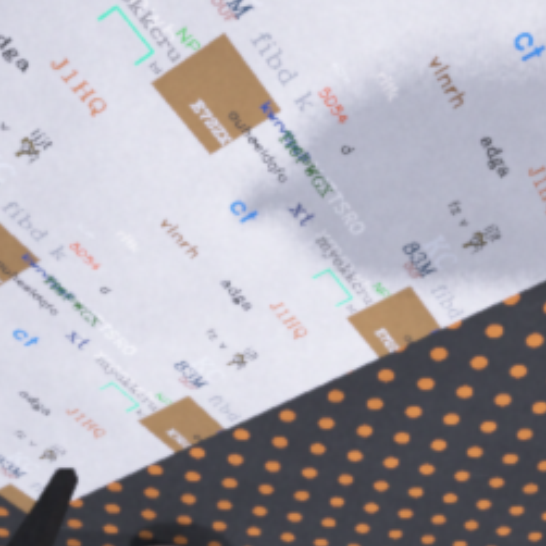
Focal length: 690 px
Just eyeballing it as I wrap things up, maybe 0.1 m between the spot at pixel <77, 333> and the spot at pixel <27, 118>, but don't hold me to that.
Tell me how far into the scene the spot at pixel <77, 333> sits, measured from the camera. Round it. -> Relative to the camera, the spot at pixel <77, 333> sits at a depth of 0.24 m.
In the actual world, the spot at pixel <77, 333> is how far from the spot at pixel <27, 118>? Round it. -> In the real scene, the spot at pixel <77, 333> and the spot at pixel <27, 118> are separated by 0.07 m, point to point.
